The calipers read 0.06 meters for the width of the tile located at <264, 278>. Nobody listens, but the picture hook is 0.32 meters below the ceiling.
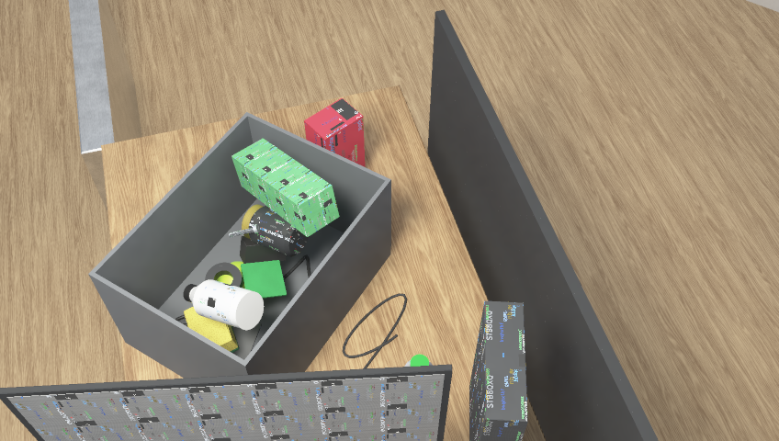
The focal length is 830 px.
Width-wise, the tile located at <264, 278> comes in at 0.06 meters.
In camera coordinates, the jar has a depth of 1.24 meters.
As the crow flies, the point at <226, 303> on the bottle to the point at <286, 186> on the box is 0.19 meters.
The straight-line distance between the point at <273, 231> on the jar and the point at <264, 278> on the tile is 0.09 meters.
